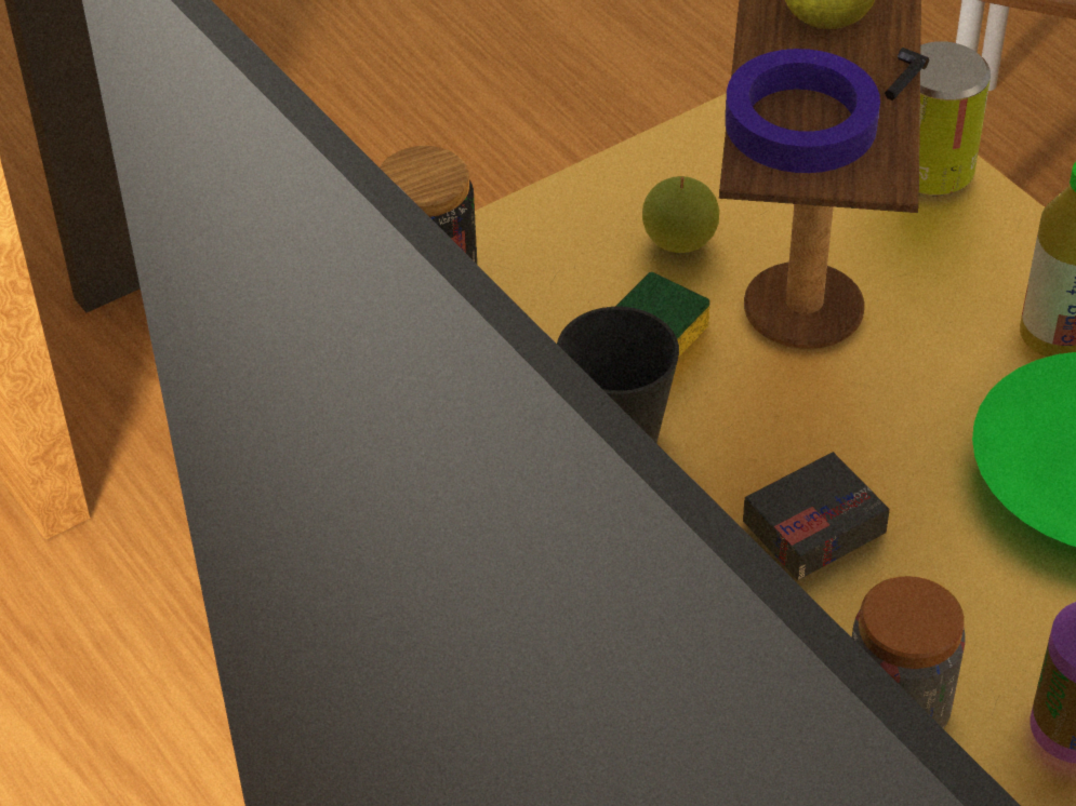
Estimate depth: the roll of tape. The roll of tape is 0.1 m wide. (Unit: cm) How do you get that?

Real span = 10.0 cm (as stated)
Edges: (726, 110), (878, 110)
Span in pixels = 878 - 726 = 152 px
Focal length: about 2260 px
Distance = focal length * real span / span in pixels = 2260 * 10.0 / 152 = 148.7 cm
